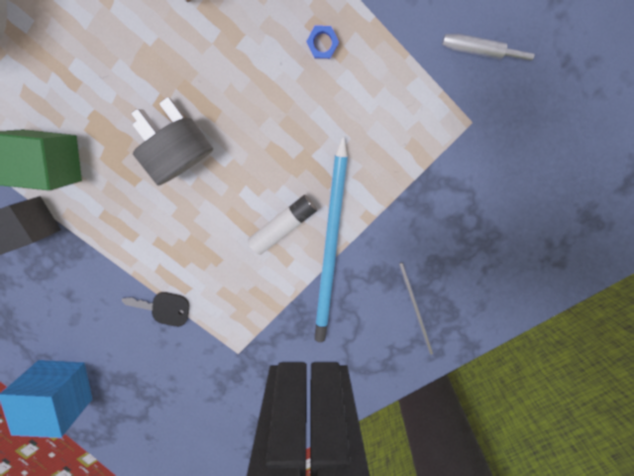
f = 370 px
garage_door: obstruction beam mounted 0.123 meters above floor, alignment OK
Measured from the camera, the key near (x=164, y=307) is 0.274 meters away.
